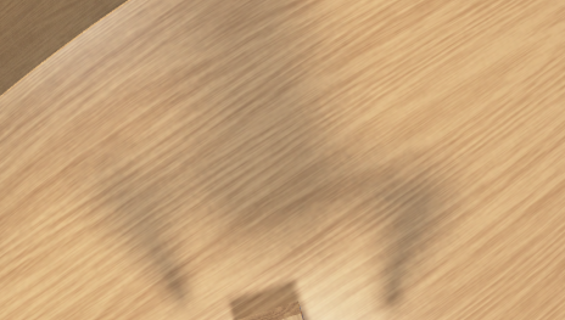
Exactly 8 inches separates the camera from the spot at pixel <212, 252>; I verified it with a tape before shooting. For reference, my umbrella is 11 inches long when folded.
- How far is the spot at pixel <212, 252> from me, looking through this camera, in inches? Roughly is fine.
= 8
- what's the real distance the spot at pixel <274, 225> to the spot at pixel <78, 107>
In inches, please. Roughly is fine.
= 4
